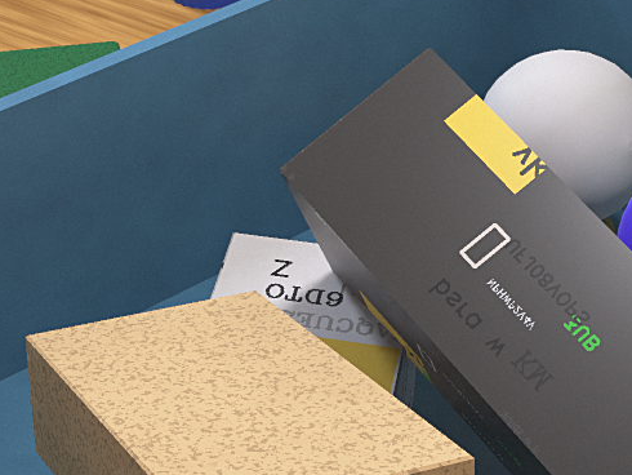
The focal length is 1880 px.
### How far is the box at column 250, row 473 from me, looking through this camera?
18.1 in

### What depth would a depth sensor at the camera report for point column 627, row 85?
27.3 in

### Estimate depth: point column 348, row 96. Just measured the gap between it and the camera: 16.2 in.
16.2 in

